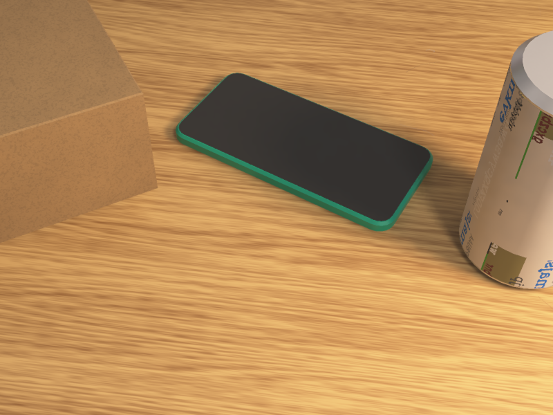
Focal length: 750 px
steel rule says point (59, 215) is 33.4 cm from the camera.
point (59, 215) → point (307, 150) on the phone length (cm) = 11.8
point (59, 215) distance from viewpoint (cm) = 33.4
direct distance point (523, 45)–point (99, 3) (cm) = 27
